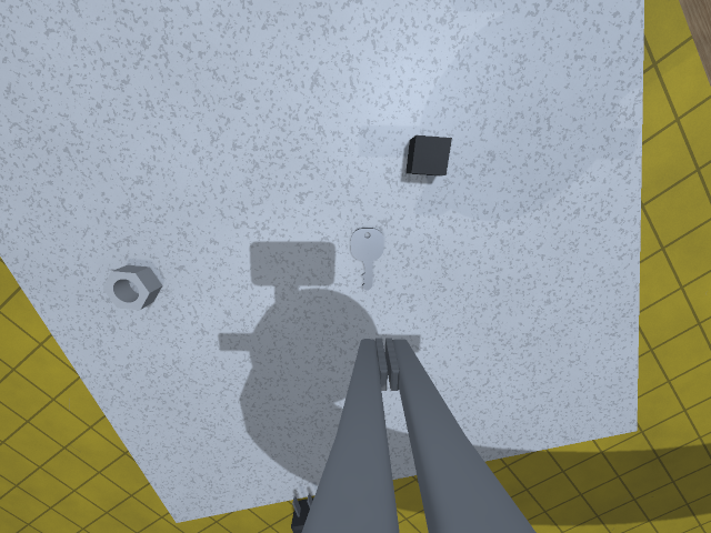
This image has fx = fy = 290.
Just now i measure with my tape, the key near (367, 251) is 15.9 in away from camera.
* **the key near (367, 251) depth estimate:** 15.9 in
